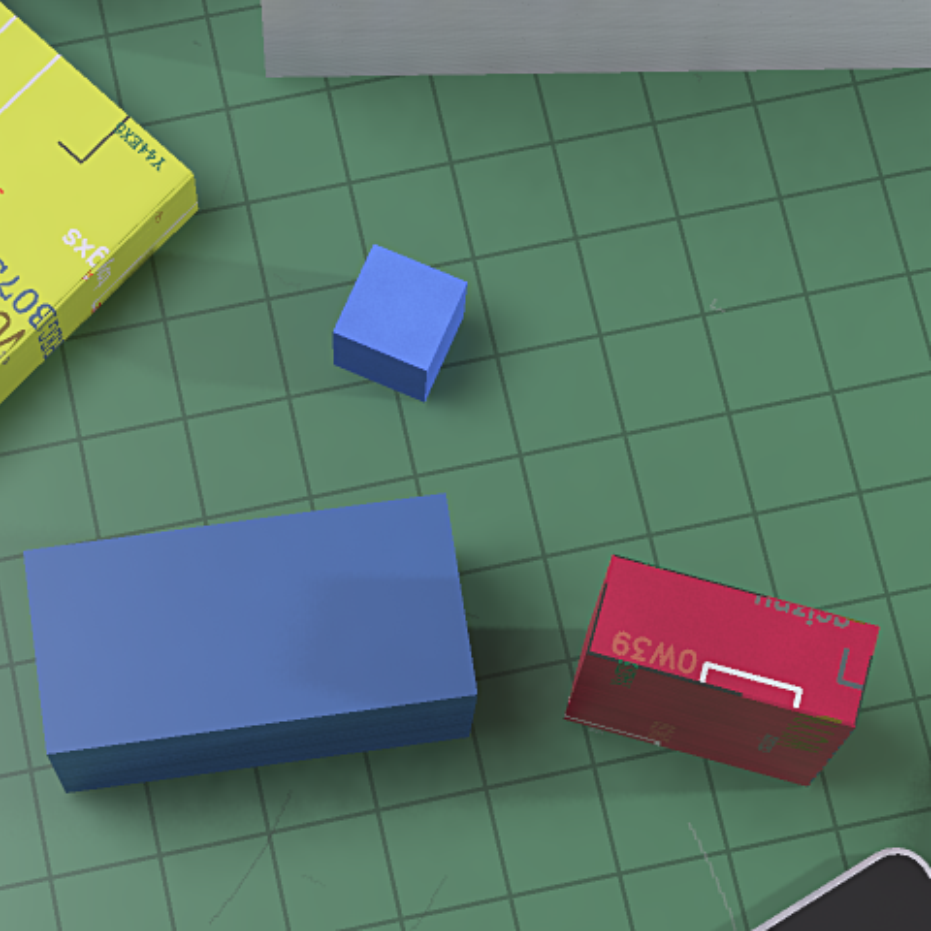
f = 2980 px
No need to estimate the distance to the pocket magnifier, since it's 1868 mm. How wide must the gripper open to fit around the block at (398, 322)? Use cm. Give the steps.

Distance from the camera ~ 86.2 cm
Opposite edges: (347, 301), (448, 343)
Apparent size = sqrt((448 - 347)**2 + (343 - 301)**2) = 109 px
Actual size = distance from the camera * apparent size / focal length = 86.2 * 109 / 2980 = 3.2 cm
